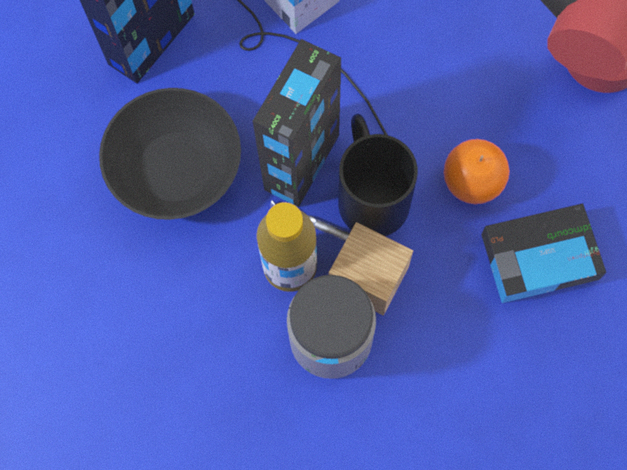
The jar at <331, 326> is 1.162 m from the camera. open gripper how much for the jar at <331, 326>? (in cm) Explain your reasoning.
Distance = 116.2 cm (as stated)
Edges: (288, 326), (375, 326)
Apparent size = 375 - 288 = 87 px
Focal length ≈ 1030 px
Actual size = distance · apparent size / focal length = 116.2 · 87 / 1030 = 9.8 cm
